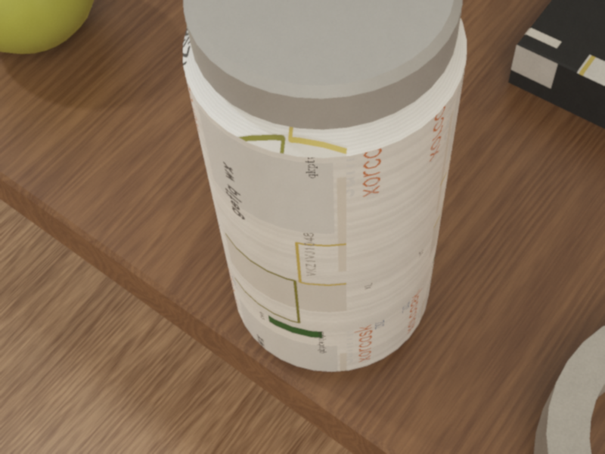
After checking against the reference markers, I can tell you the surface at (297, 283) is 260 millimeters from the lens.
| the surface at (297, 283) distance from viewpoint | 260 millimeters |
